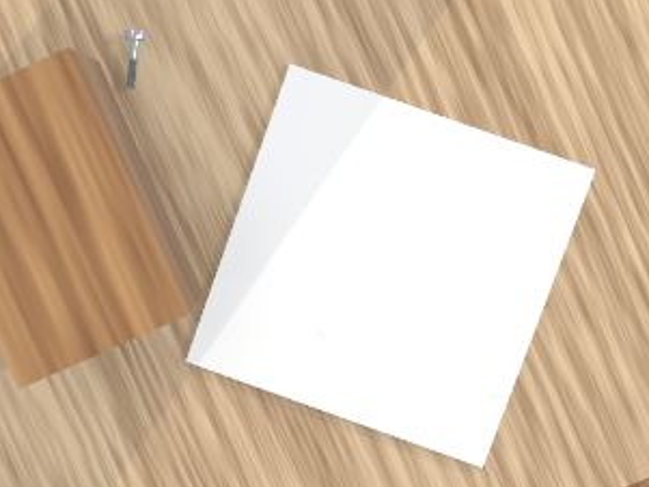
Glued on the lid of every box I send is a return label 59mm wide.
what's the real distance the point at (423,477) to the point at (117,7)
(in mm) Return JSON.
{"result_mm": 178}

